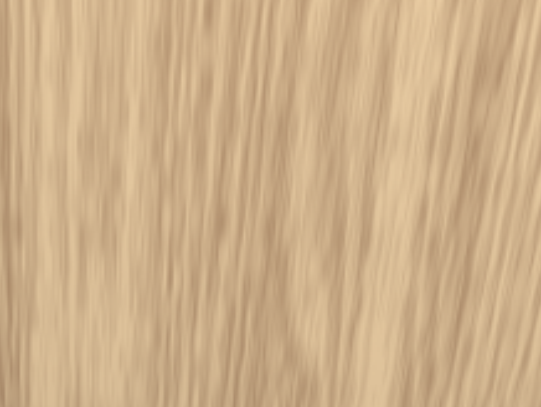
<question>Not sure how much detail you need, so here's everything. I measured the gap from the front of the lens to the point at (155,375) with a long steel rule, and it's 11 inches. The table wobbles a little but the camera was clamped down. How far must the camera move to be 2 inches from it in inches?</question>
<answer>9</answer>
